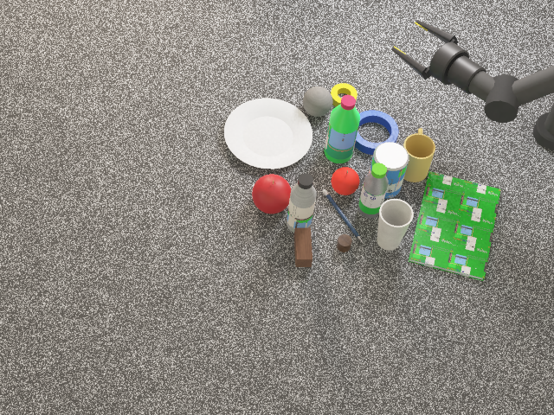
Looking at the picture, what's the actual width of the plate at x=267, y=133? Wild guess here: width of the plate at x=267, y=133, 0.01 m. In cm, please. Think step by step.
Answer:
Depth ~ 243.1 cm
Opposite edges: (224, 133), (312, 133)
Span in the image = 312 - 224 = 88 px
Focal length ~ 1110 px
Actual span = depth * span in the image / focal length = 243.1 * 88 / 1110 = 19.3 cm
